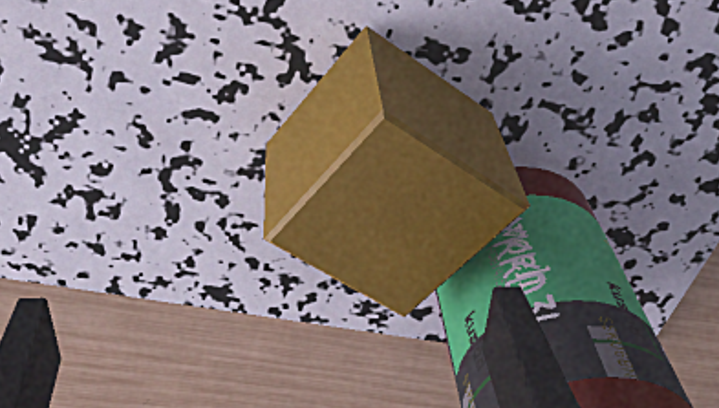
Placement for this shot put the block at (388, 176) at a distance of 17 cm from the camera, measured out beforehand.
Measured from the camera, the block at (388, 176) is 17 cm away.
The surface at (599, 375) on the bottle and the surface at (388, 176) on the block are 6 cm apart.
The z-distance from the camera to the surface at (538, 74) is 21 cm.
